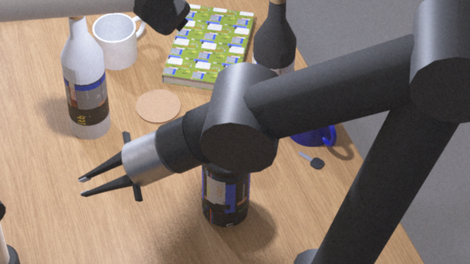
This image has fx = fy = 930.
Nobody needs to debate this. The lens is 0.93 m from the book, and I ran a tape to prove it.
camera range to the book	0.93 m
